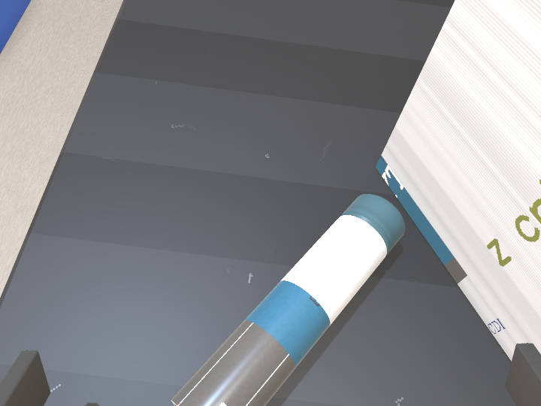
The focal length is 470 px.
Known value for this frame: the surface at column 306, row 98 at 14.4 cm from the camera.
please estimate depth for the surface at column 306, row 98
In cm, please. The range from the camera to the surface at column 306, row 98 is 14.4 cm.
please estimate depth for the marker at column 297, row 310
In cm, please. The distance between the lens and the marker at column 297, row 310 is 9.5 cm.
